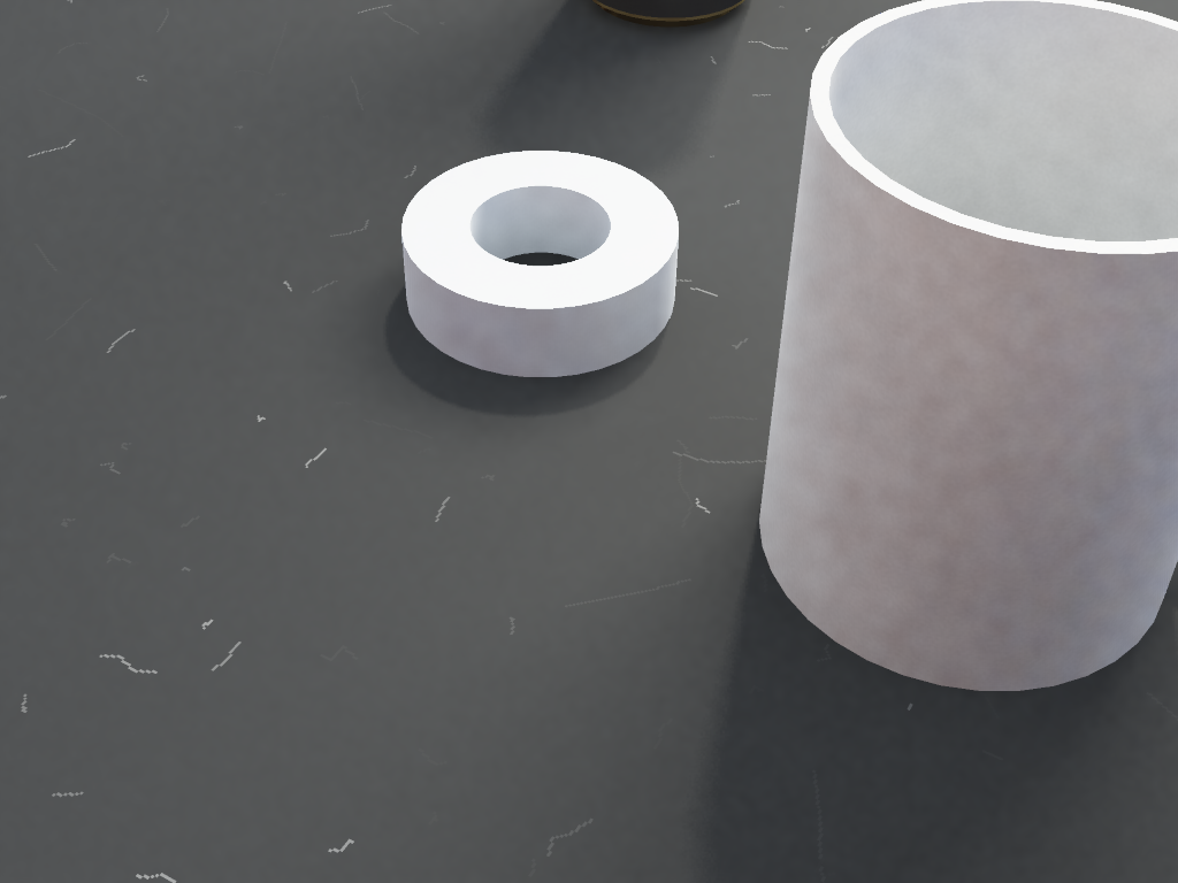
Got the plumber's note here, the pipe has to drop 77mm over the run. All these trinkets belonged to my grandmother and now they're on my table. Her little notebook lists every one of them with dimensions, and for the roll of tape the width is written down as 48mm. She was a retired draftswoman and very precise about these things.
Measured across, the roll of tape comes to 48mm.
